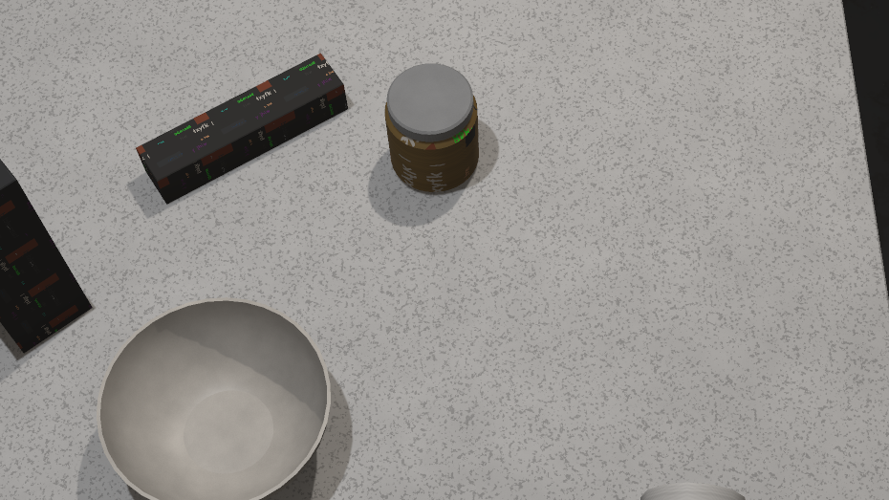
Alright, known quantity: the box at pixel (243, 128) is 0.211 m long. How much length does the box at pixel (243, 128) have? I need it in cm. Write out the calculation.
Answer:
True size ≈ 21.1 cm (as stated)
No estimate is needed, so the answer is 21.1 cm.
